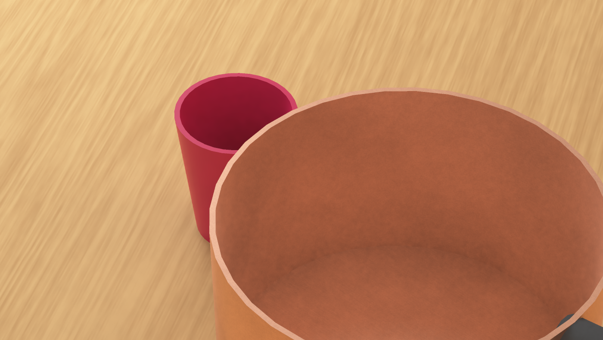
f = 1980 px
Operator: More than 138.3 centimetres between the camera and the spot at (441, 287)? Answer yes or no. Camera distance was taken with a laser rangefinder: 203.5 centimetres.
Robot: yes
